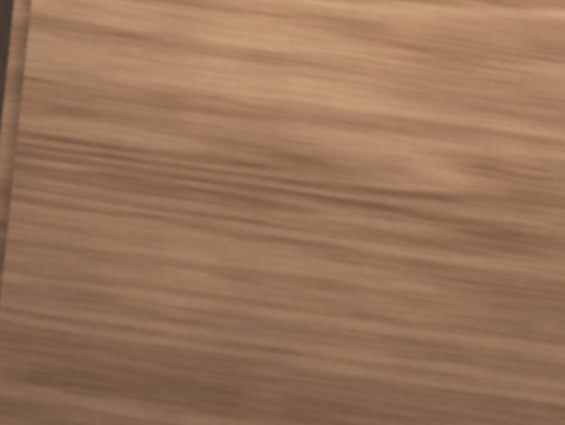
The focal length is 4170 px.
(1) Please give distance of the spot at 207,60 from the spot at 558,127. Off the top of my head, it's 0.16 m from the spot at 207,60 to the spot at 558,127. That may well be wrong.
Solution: That's roughly 0.15 m.
